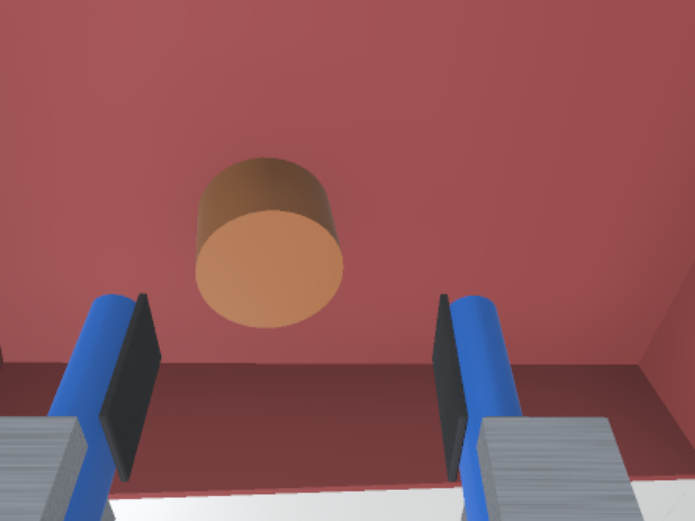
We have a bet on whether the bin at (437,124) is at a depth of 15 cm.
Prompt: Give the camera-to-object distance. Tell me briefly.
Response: It's roughly 19.4 cm from the lens.

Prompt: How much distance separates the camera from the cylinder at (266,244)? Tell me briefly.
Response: About 17.6 cm from the camera.

